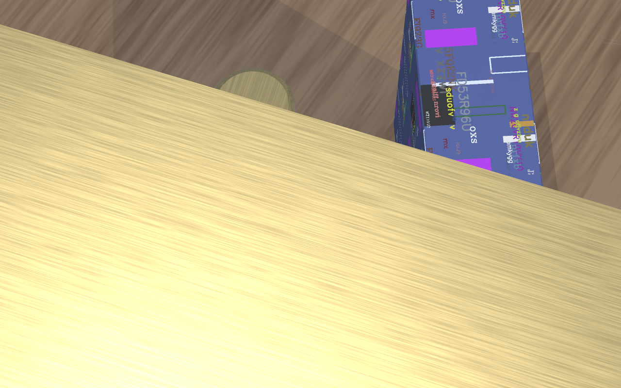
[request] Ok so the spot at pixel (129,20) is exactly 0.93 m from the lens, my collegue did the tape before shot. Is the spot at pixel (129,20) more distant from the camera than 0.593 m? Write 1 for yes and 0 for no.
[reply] 1
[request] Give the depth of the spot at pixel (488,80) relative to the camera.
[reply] 0.706 m from the camera.
